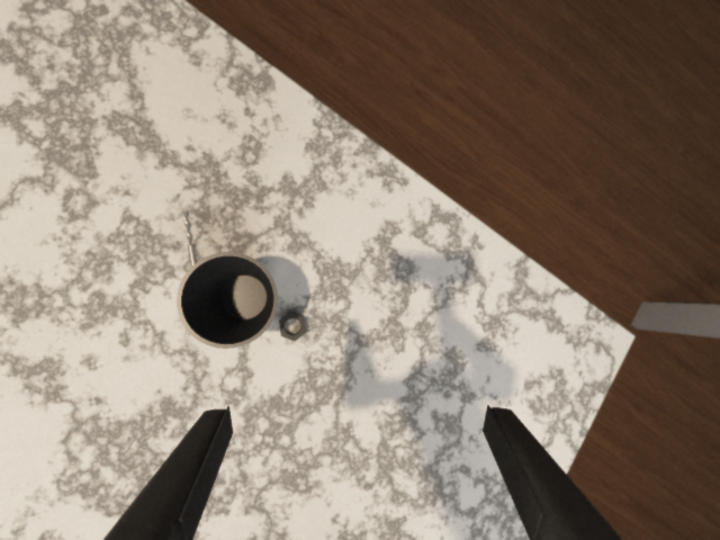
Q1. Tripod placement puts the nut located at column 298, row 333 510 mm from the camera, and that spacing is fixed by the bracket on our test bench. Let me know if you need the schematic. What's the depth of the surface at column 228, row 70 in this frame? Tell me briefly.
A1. Depth: 530 mm.

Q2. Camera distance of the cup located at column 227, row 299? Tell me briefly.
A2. 507 mm.

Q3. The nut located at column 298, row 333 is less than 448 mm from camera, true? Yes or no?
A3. No

